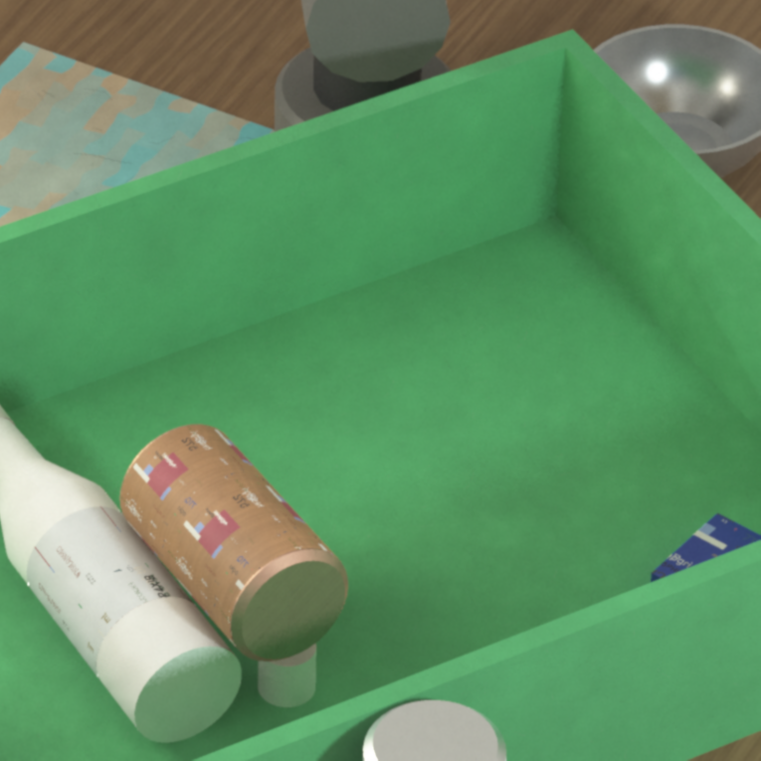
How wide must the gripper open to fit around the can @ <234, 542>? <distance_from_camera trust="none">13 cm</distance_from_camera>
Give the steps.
Distance from the camera ~ 260.7 cm
Opposite edges: (183, 586), (283, 498)
Size in the image = sqrt((283 - 183)**2 + (586 - 498)**2) = 133 px
Focal length ~ 5310 px
Real size = distance from the camera * size in the image / focal length = 260.7 * 133 / 5310 = 6.5 cm
